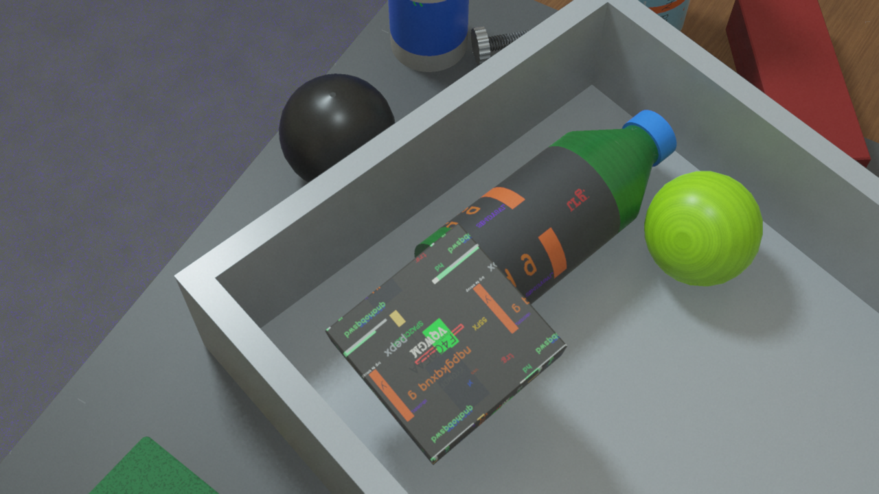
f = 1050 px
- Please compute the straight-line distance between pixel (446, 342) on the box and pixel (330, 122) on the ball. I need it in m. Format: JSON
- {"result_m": 0.155}
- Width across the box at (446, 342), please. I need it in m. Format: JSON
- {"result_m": 0.081}
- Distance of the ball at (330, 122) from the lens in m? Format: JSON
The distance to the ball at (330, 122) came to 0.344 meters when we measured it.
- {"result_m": 0.344}
